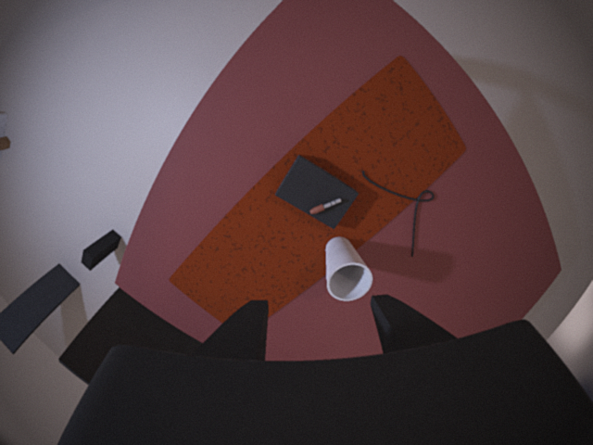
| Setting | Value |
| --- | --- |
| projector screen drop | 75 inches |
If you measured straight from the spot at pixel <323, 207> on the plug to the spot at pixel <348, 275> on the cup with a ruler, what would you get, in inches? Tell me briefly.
Straight line: 4.9 inches.
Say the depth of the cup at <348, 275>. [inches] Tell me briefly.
Maybe 16.1 inches.
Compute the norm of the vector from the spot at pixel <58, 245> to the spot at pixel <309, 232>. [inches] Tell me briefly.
Close to 96.1 inches.
